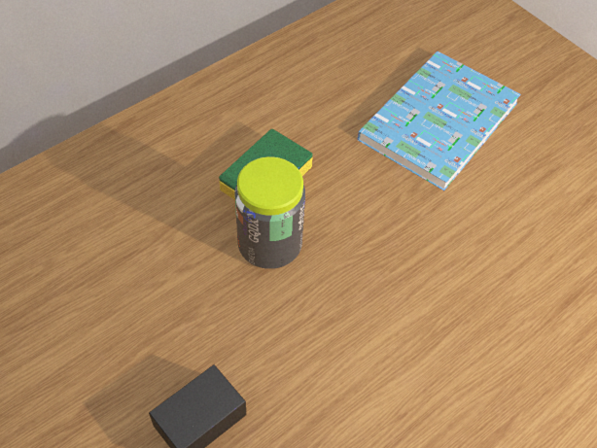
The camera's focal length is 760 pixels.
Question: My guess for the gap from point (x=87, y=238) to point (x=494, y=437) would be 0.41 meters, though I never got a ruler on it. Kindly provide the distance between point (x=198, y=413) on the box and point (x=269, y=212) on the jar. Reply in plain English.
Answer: Just about 0.214 meters.

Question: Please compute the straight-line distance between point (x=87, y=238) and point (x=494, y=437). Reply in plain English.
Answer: About 0.508 meters.

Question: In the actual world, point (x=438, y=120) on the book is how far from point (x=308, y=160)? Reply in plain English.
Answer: Close to 0.19 meters.

